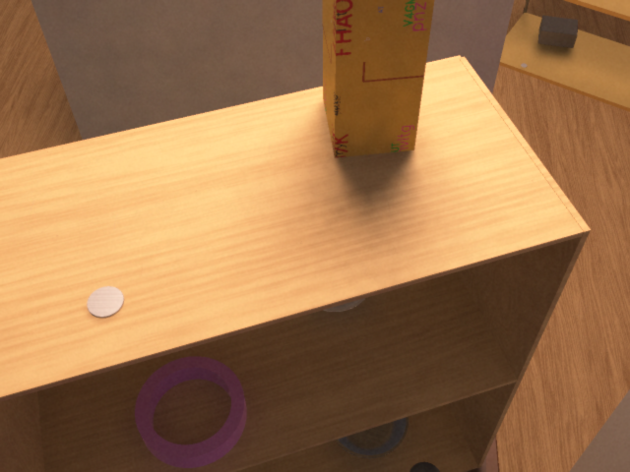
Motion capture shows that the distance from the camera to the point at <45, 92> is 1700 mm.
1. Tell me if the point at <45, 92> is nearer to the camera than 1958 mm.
yes
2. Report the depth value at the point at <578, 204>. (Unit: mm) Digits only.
1463
